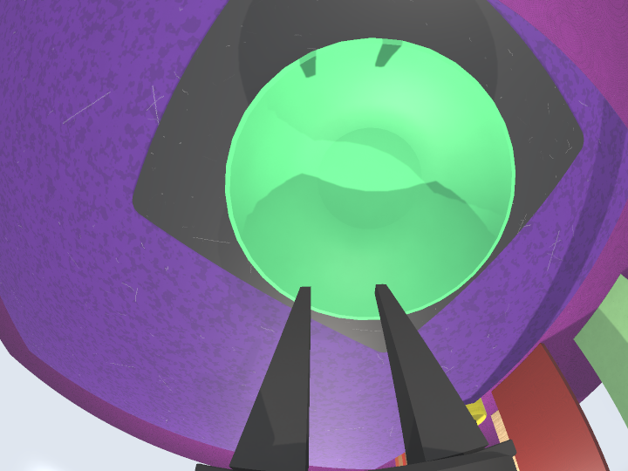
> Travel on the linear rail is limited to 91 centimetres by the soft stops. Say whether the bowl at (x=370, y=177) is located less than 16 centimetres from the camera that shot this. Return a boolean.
false
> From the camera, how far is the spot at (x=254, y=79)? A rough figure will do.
~17 centimetres
